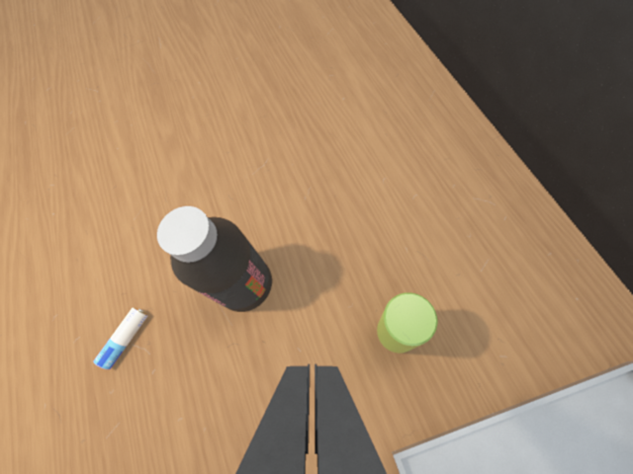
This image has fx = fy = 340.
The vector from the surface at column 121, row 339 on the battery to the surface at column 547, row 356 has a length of 13.2 in.
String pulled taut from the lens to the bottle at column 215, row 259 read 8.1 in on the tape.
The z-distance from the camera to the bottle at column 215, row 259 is 8.1 in.
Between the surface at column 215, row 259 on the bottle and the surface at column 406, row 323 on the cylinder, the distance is 4.9 in.
